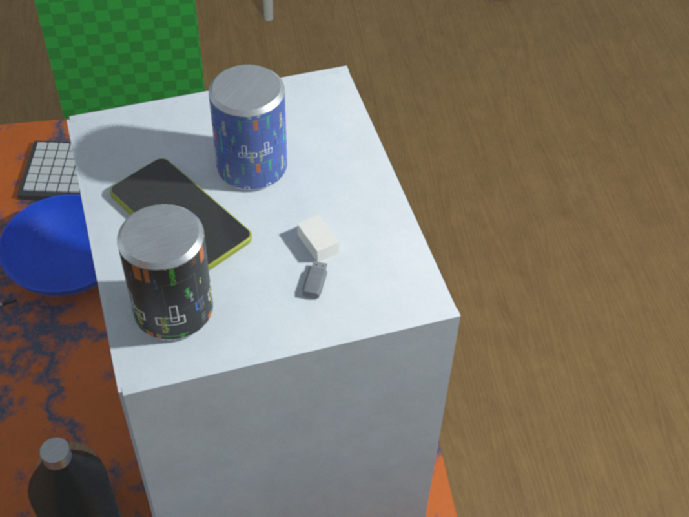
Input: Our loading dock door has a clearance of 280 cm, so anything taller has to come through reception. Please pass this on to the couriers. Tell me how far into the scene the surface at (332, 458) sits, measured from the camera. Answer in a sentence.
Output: The z-distance from the camera to the surface at (332, 458) is 111.9 cm.
